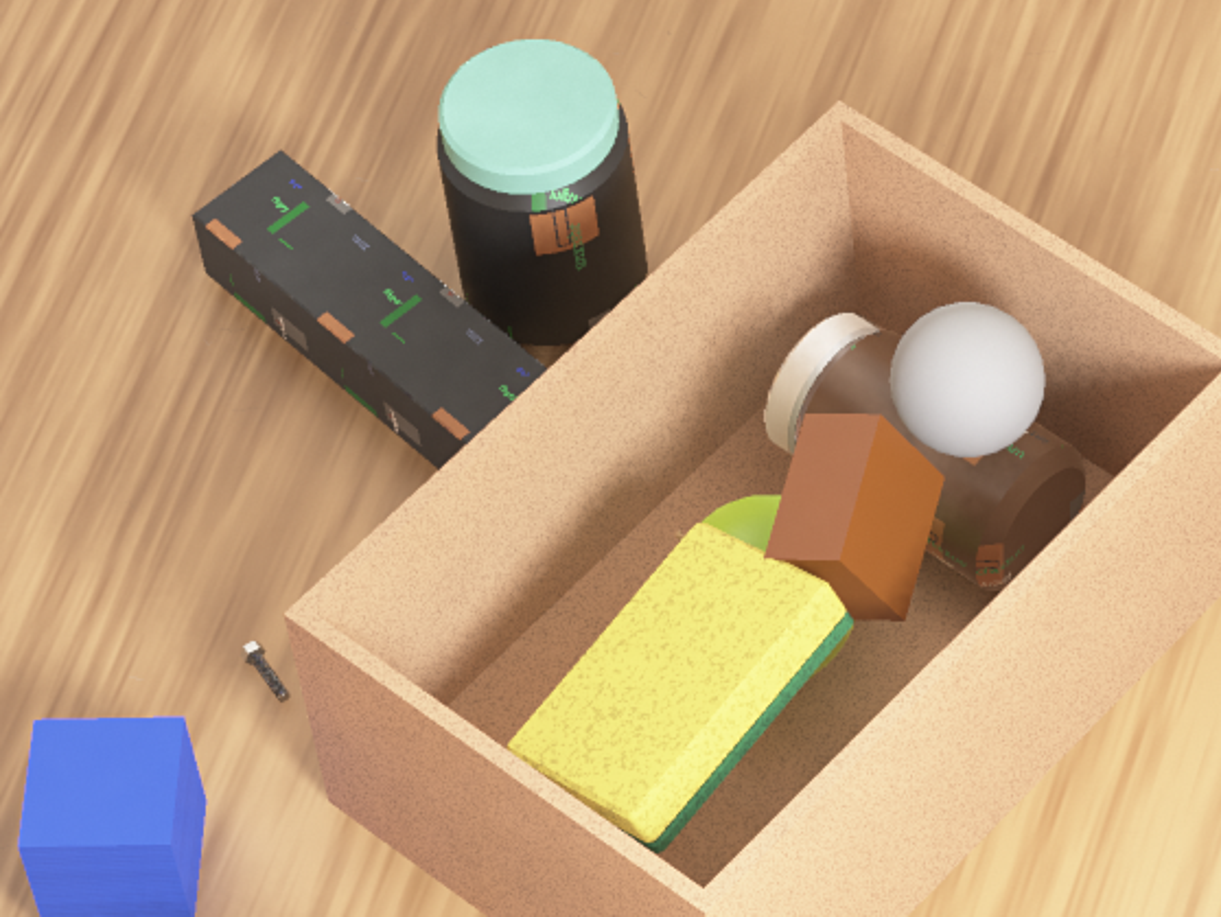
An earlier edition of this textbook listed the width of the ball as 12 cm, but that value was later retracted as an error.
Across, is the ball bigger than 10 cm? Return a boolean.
False
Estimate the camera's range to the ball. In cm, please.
215 cm.
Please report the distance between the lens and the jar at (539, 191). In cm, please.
224 cm.
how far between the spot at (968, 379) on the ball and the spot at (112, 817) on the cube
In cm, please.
34 cm.
